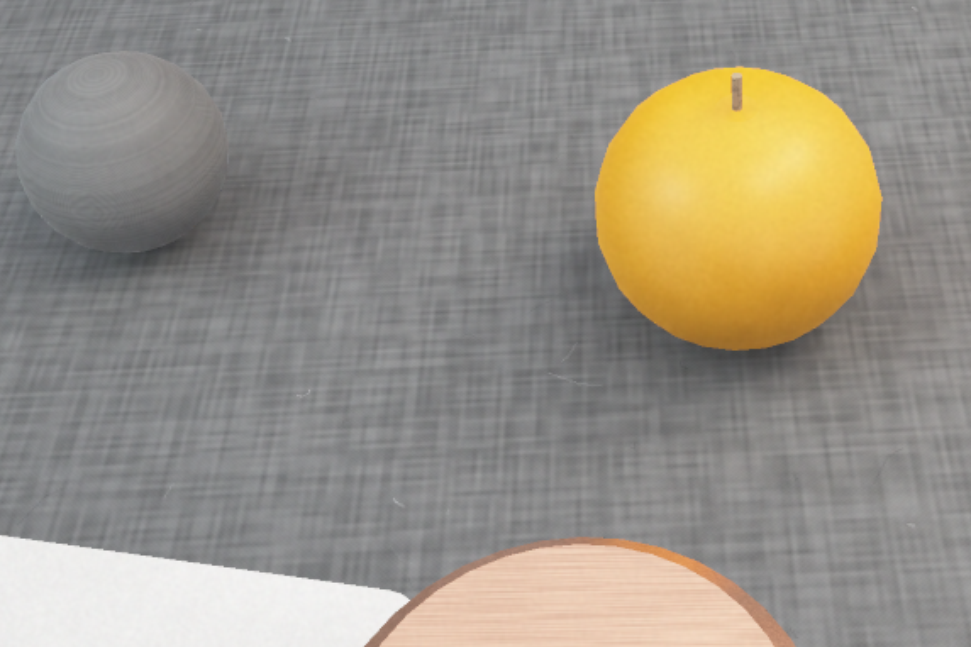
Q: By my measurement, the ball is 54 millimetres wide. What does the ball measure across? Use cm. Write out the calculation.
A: True size ≈ 5.4 cm (given)
There's nothing to calculate: the width is 5.4 cm.
